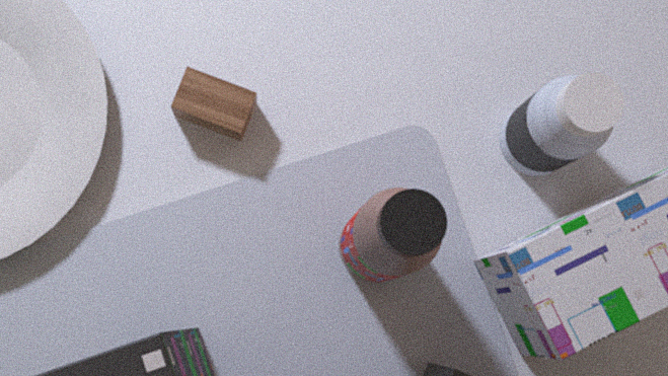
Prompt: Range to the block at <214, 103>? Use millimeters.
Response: 543mm or so.

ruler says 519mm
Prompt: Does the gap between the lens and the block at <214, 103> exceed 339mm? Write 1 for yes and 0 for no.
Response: 1

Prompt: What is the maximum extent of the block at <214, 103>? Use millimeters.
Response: It's 43mm long.

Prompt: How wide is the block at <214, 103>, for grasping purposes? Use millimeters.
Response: 27mm wide.

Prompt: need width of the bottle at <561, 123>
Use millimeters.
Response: 39mm

